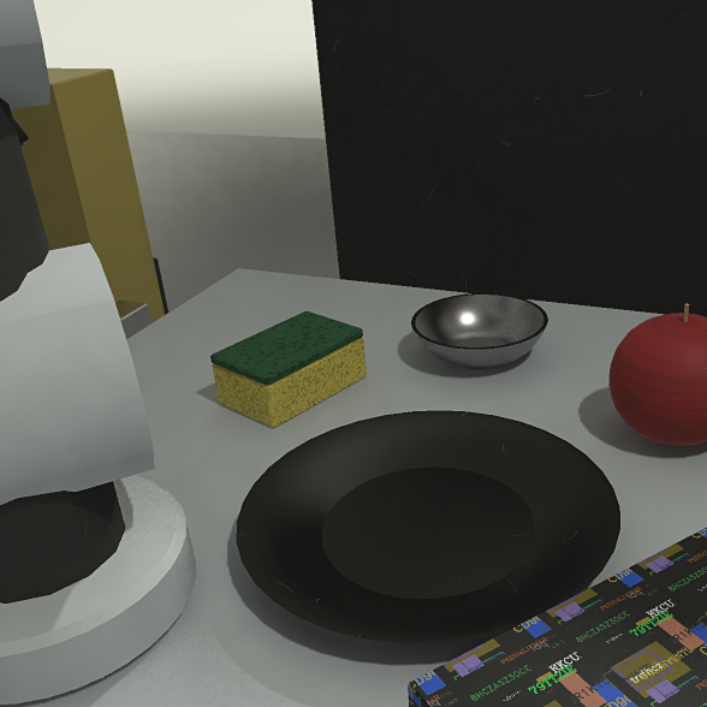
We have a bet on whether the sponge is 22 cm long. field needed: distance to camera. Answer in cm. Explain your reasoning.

Physical size ≈ 10.6 cm
Opposite edges: (219, 401), (362, 335)
Size in pixels = √((362 − 219)² + (401 − 335)²) = 157 px
Focal length ≈ 880 px
Depth = focal length × physical size ÷ size in pixels = 880 × 10.6 ÷ 157 = 59.4 cm
